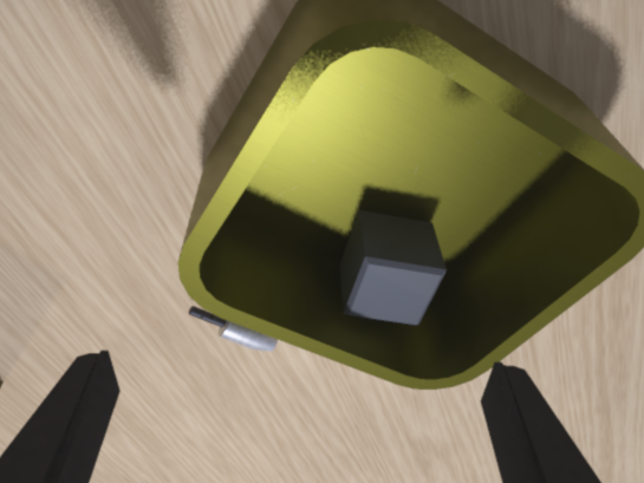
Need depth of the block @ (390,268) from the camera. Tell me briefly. Maybe 156 millimeters.
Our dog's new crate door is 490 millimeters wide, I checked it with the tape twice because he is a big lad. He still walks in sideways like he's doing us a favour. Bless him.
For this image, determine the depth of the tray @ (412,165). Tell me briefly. The camera is 162 millimeters from the tray @ (412,165).
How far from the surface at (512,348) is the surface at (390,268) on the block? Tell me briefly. roughly 42 millimeters
